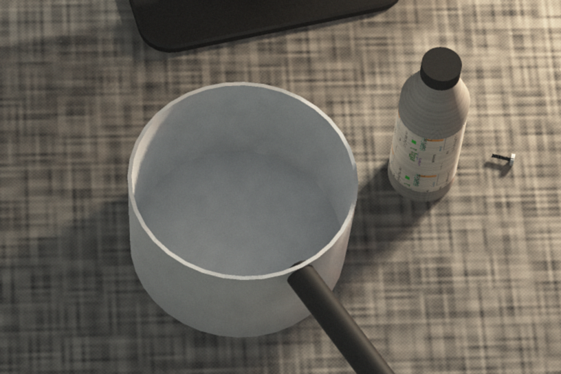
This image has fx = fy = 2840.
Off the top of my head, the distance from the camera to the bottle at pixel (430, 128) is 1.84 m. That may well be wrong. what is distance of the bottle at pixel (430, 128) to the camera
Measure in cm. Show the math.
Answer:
Actual size: about 5.2 cm
Edges: (397, 117), (464, 131)
Size in pixels = sqrt((464 - 397)^2 + (131 - 117)^2) = 68 px
Depth = focal length * actual size / size in pixels = 2840 * 5.2 / 68 = 217.2 cm
